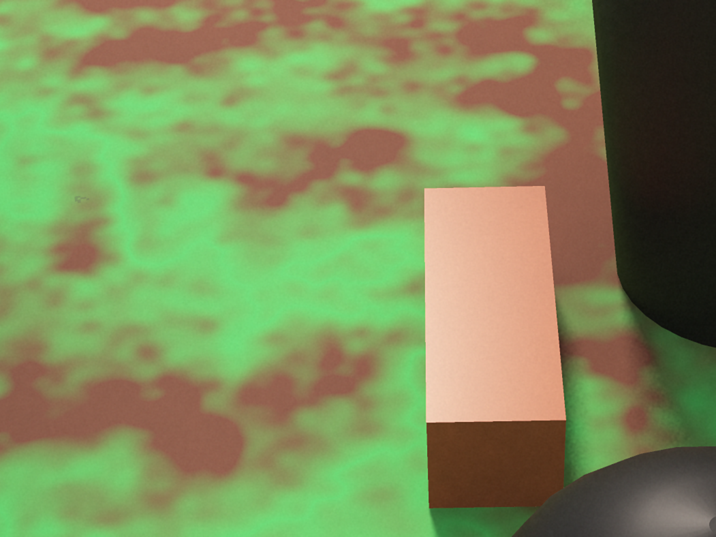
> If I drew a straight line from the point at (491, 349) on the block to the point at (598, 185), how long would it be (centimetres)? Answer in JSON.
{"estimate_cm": 8.1}
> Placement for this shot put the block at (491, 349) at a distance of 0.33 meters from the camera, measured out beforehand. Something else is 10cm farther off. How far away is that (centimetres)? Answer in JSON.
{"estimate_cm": 43}
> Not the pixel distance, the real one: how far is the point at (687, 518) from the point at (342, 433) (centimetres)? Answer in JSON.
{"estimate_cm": 11.9}
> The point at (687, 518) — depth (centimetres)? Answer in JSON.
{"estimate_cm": 23.5}
